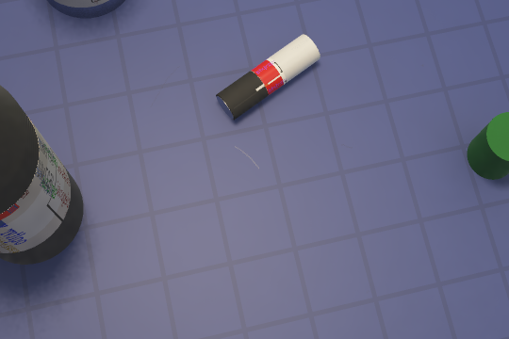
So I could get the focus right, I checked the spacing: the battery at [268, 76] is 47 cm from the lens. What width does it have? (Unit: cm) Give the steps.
Depth = 47.0 cm (from the question)
Edge pixels: (260, 64), (277, 89)
Size in pixels = sqrt((277 - 260)**2 + (89 - 64)**2) = 30 px
Focal length ~ 820 px
True size = depth * size in pixels / focal length = 47.0 * 30 / 820 = 1.7 cm
